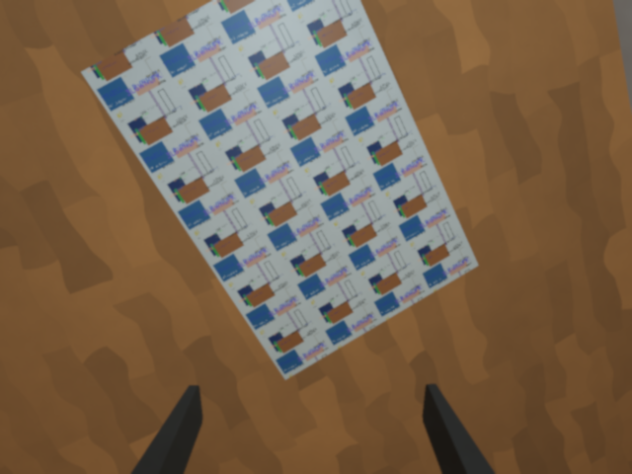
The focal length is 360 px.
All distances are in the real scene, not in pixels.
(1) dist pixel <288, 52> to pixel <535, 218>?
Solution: 26.8 cm
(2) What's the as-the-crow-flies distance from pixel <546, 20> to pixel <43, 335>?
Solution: 49.3 cm
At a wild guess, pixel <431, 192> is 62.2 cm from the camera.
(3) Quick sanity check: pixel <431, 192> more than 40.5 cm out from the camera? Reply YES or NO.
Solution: NO
